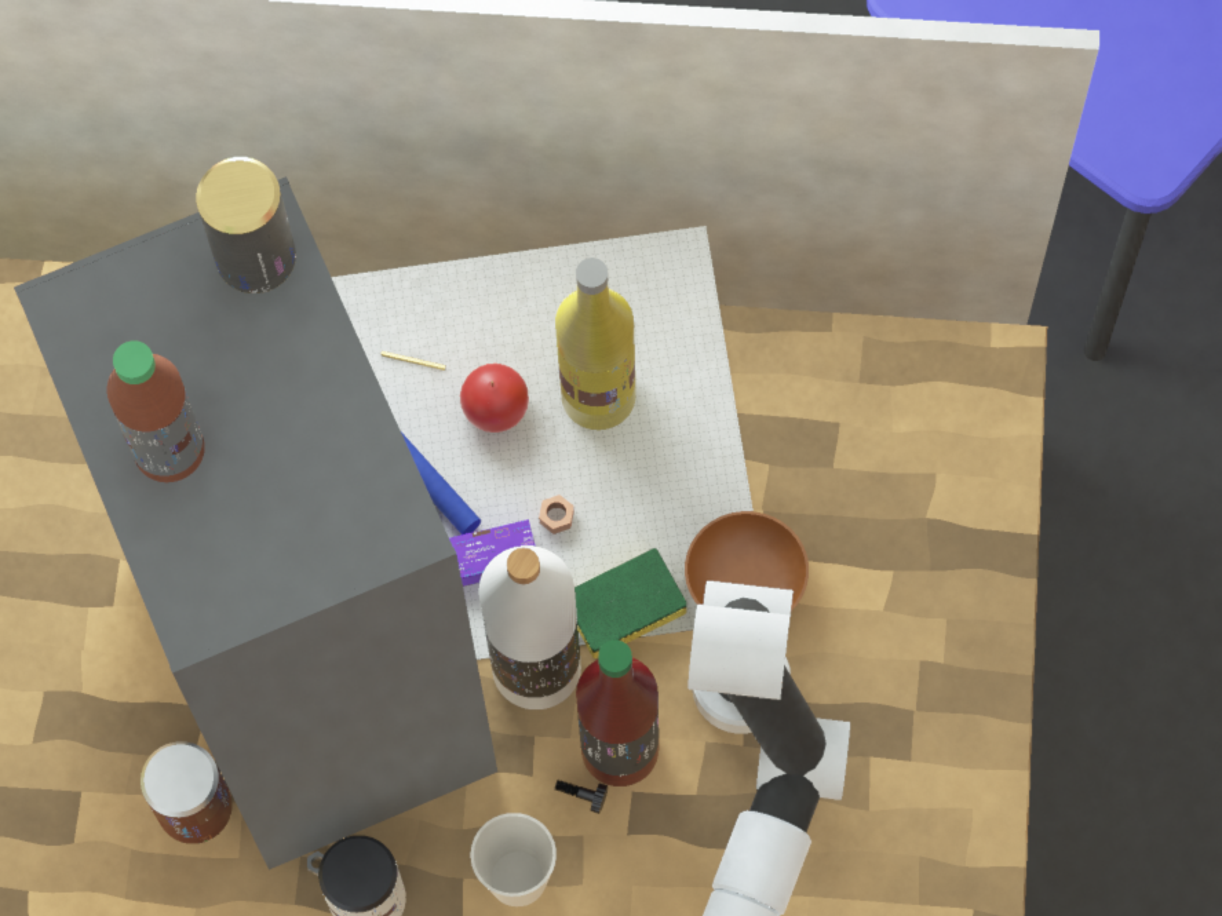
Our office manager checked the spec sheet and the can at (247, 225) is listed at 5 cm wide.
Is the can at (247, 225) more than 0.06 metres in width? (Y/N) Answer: N
